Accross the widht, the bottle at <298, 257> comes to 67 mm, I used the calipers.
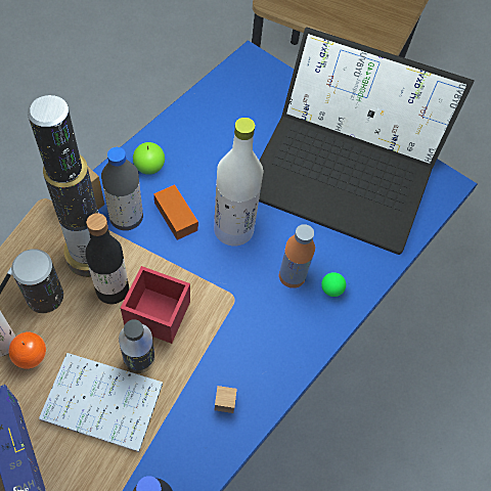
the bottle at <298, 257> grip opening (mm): 67
